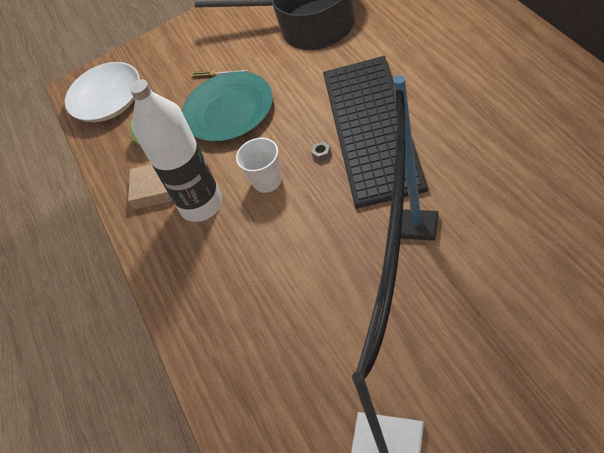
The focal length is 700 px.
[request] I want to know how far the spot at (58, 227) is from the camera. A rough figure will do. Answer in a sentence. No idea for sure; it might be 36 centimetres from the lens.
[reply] That's 226 centimetres.
